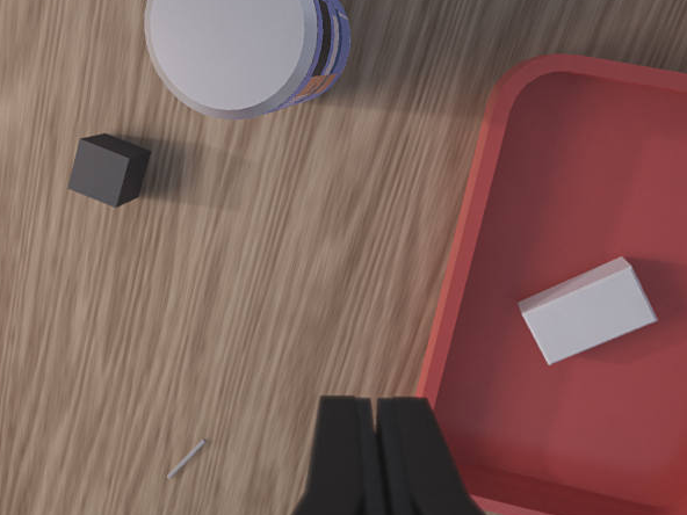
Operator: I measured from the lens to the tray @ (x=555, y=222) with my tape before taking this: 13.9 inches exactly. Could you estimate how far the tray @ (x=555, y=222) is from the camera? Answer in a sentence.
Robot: The distance from the camera to the tray @ (x=555, y=222) is 13.9 inches.
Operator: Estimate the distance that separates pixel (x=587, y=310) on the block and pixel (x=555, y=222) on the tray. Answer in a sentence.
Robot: The 3D distance between pixel (x=587, y=310) on the block and pixel (x=555, y=222) on the tray comes to 2 inches.
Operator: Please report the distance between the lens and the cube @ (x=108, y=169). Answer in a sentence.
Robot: The range from the camera to the cube @ (x=108, y=169) is 13.6 inches.
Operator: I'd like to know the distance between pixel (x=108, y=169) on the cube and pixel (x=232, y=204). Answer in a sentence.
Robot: As the crow flies, pixel (x=108, y=169) on the cube to pixel (x=232, y=204) is 2.9 inches.
